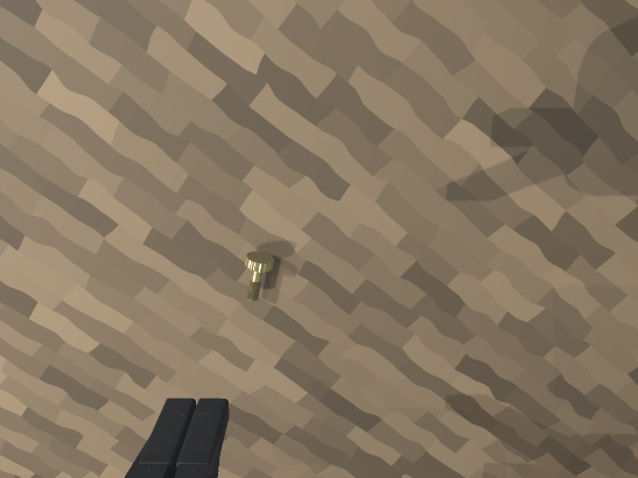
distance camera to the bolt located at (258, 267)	7.9 in
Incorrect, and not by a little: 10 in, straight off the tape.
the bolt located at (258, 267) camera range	10 in
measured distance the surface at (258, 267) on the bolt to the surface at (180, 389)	4.2 in
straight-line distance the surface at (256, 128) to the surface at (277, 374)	5.9 in
